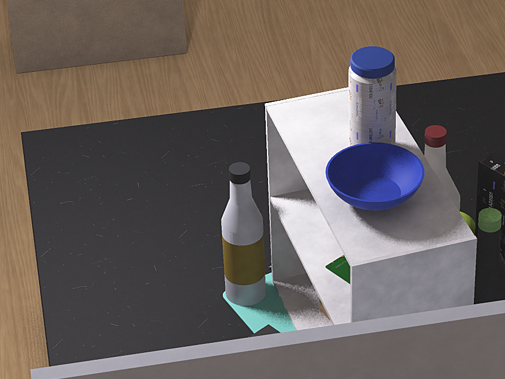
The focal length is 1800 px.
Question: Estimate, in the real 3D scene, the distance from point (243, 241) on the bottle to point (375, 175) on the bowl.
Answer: About 30 cm.

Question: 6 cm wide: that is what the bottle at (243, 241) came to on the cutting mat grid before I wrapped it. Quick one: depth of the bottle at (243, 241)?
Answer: About 266 cm.

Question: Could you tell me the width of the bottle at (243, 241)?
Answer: 6 cm.

